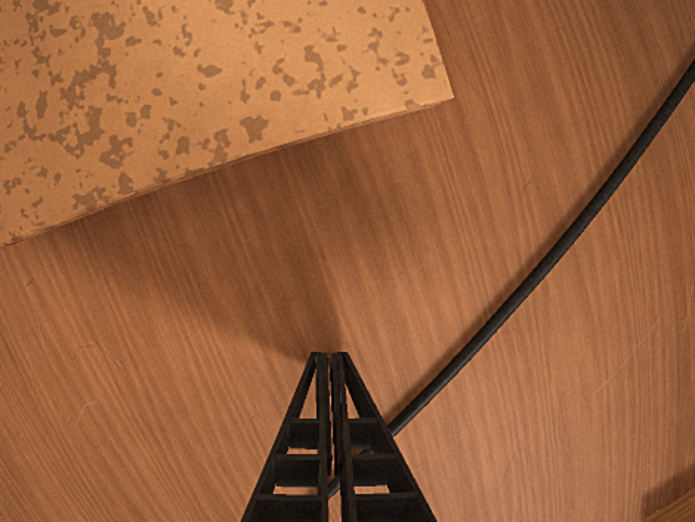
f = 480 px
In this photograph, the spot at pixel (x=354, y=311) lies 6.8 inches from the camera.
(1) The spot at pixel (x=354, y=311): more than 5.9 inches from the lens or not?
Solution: yep
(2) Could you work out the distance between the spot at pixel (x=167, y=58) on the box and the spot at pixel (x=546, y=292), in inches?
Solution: 6 inches
